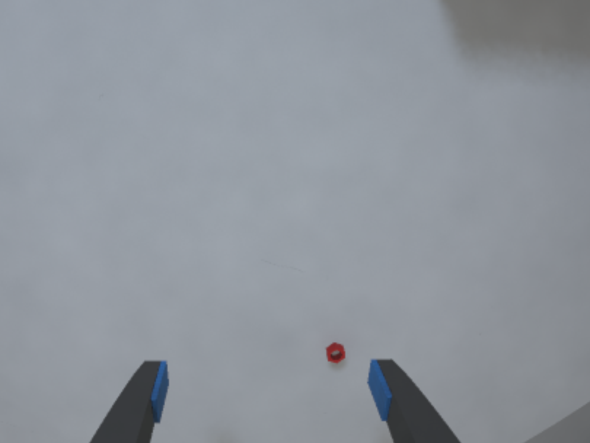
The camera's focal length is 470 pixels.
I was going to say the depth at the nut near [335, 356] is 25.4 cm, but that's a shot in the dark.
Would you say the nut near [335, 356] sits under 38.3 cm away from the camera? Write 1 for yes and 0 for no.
1
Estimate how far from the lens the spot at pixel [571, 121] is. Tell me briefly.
22.3 cm or so.
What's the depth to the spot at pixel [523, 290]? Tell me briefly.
About 25.4 cm.
